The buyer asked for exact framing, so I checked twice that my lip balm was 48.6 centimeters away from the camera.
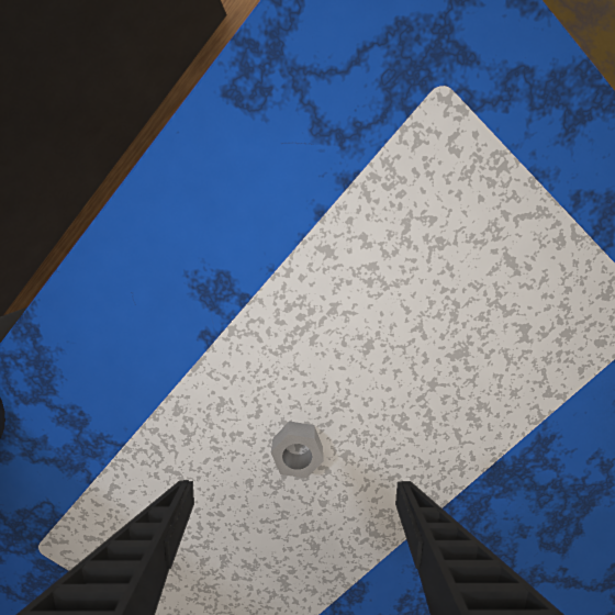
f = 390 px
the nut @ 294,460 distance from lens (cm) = 27.9
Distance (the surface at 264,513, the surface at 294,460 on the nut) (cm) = 5.8
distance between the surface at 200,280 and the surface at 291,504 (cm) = 18.4
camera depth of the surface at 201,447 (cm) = 28.4
